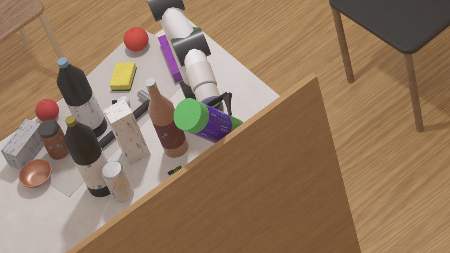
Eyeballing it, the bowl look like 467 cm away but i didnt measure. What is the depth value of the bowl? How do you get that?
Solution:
Physical size ≈ 9.8 cm
Edge pixels: (18, 173), (51, 173)
Size in the image = 51 − 18 = 33 px
Focal length ≈ 1220 px
Distance from the camera = focal length × physical size ÷ size in the image = 1220 × 9.8 ÷ 33 = 362.3 cm
